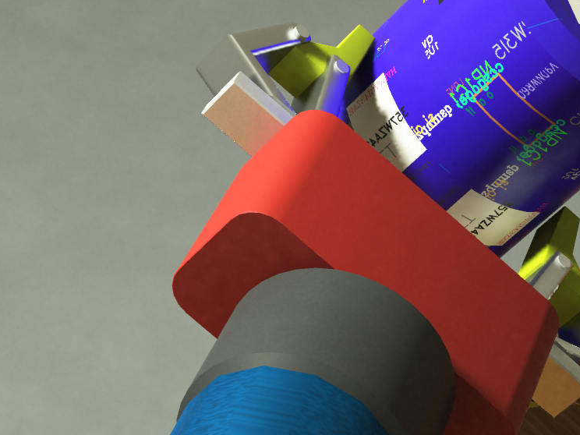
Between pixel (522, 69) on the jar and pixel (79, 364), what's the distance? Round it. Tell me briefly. Straight-line distance, pixel (522, 69) on the jar to pixel (79, 364): 40 in.
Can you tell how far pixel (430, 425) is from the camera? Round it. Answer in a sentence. The range from the camera to pixel (430, 425) is 24 in.
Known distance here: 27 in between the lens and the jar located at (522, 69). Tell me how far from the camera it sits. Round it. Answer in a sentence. The camera depth at the jar located at (522, 69) is 27 in.
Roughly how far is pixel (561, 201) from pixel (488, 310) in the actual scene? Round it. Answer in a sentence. Measured in 3D, the distance from pixel (561, 201) to pixel (488, 310) is 3 in.
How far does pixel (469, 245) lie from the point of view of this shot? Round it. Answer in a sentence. Pixel (469, 245) has a depth from the camera of 26 in.
